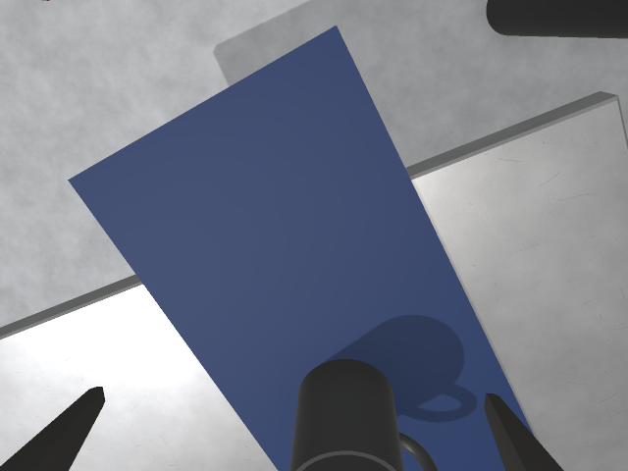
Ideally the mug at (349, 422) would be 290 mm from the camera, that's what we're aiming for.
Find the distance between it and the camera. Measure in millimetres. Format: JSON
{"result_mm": 318}
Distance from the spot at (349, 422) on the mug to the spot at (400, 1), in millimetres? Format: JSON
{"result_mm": 768}
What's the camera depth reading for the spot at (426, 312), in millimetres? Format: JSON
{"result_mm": 361}
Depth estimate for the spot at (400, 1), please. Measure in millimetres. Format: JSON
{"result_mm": 870}
